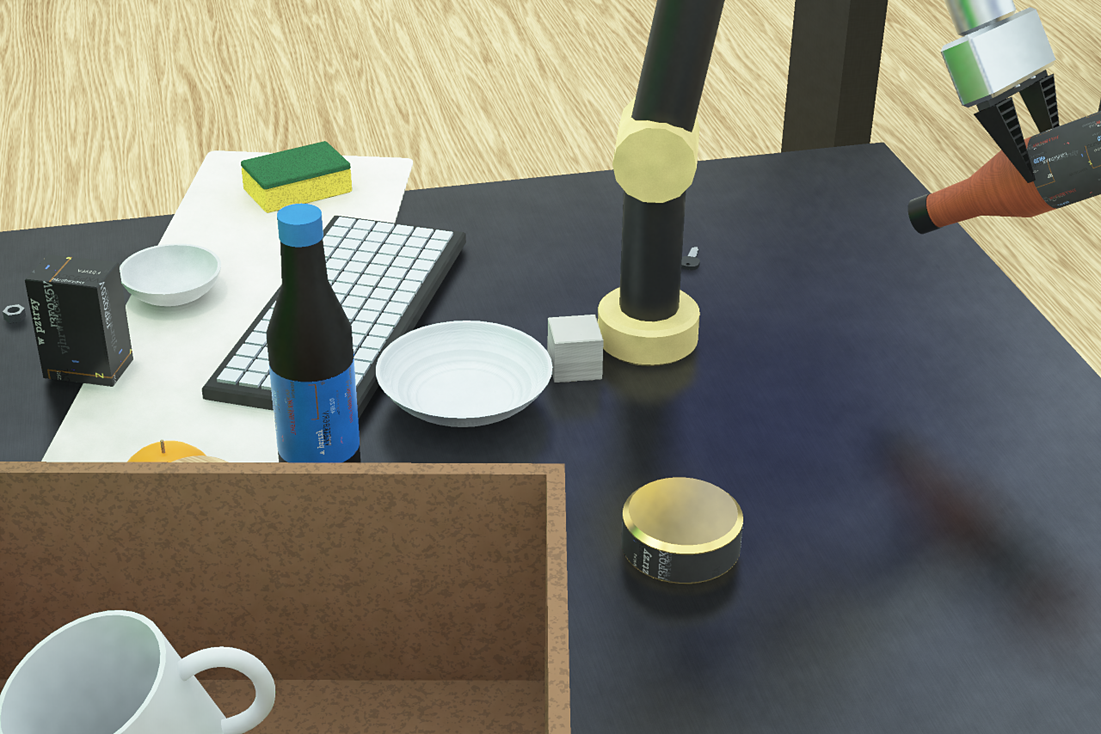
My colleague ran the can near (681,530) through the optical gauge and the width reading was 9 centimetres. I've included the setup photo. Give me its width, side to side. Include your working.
Actual span = 9.0 cm (given)
No estimate is needed, so the answer is 9.0 cm.
